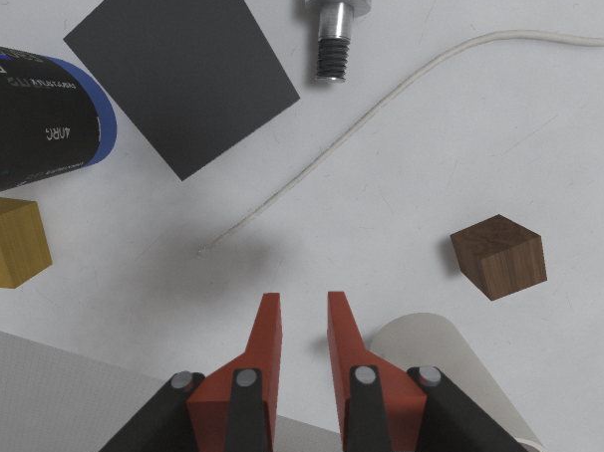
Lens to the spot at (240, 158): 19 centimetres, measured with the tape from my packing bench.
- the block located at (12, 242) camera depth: 18.1 centimetres
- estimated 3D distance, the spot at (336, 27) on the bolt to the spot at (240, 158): 9.6 centimetres
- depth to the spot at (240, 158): 19 centimetres
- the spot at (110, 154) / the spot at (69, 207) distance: 5.5 centimetres
